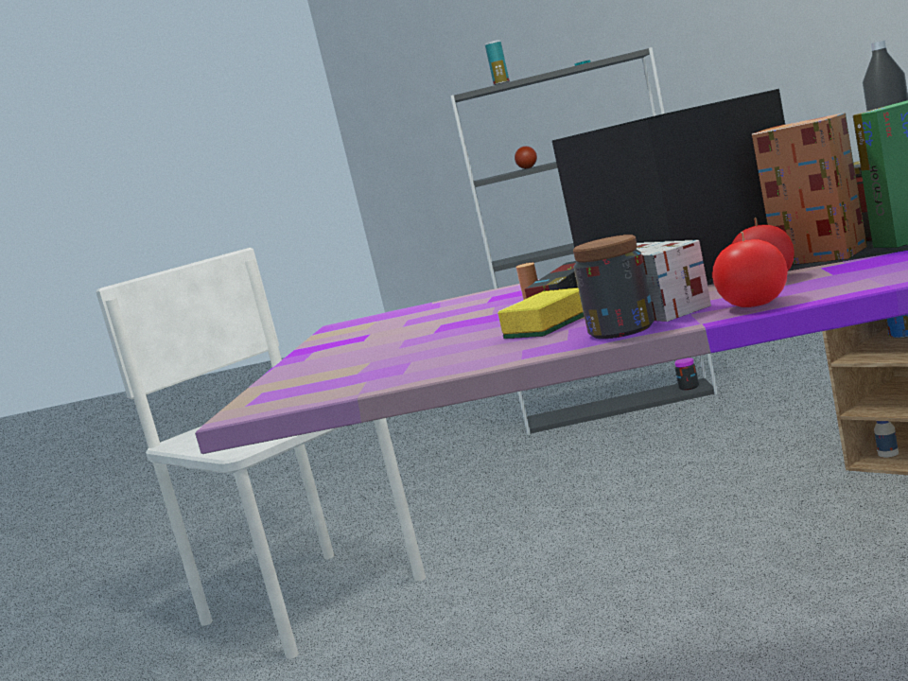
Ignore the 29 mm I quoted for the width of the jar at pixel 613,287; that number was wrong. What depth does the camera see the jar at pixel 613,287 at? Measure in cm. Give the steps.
Actual size ~ 7.3 cm
Opposite edges: (580, 294), (646, 281)
Size in the image = sqrt((646 - 580)**2 + (294 - 281)**2) = 67 px
Focal length ~ 1020 px
Depth = focal length * actual size / size in the image = 1020 * 7.3 / 67 = 111.1 cm
